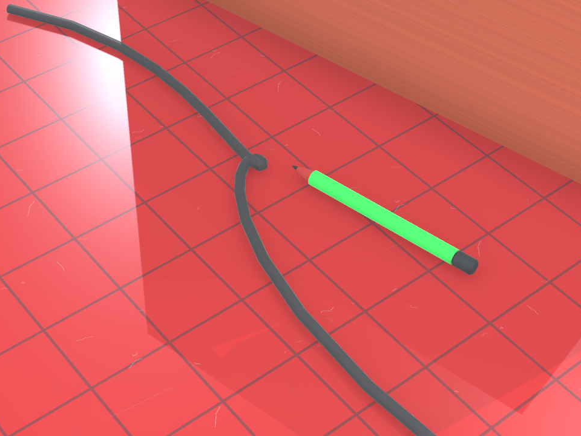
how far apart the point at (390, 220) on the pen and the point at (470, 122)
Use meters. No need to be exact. 0.1
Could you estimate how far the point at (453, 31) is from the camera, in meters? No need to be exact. 0.65
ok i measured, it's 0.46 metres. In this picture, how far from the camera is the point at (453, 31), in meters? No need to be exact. 0.46
